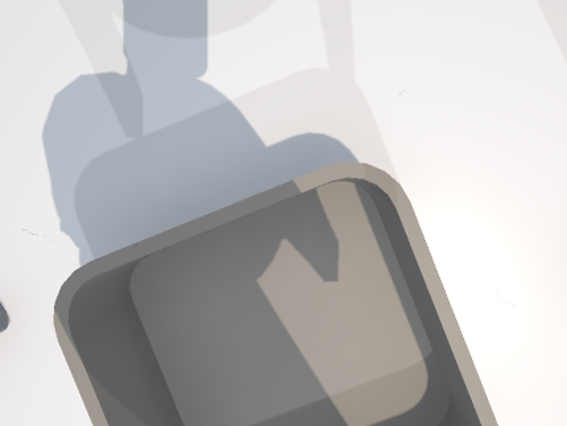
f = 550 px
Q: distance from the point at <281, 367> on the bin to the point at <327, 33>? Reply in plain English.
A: About 6.8 inches apart.
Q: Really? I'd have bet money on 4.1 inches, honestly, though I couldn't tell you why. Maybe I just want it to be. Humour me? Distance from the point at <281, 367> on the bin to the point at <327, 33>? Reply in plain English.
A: Estimated: 6.8 inches.
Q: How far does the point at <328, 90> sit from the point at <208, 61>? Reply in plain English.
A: Approximately 2.5 inches.
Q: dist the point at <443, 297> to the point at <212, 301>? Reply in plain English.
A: They're about 4.9 inches apart.
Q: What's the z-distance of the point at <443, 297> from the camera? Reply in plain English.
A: The depth is 8.2 inches.
